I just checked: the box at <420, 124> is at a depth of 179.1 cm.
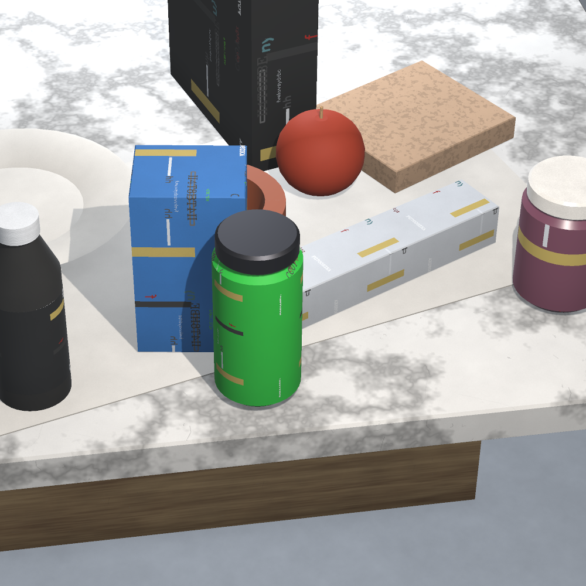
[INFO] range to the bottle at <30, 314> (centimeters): 140.9
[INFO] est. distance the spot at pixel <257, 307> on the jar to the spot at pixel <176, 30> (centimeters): 55.5
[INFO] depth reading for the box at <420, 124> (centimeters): 179.1
